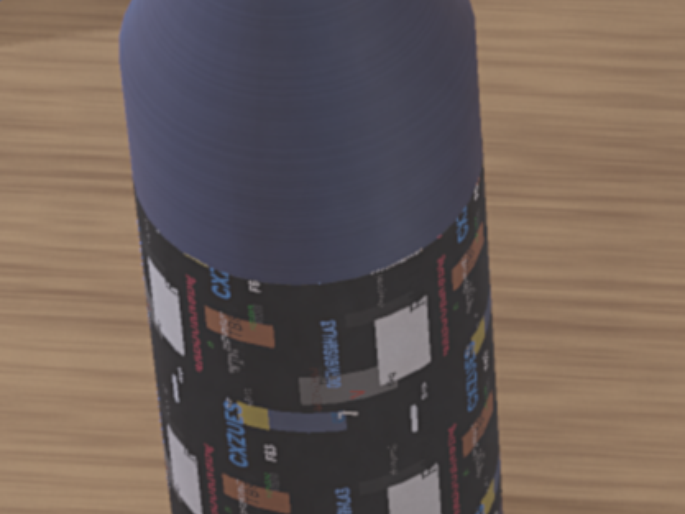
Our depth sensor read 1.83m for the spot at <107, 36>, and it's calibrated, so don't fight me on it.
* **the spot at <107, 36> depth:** 1.83m
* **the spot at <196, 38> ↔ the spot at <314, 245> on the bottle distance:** 0.06m
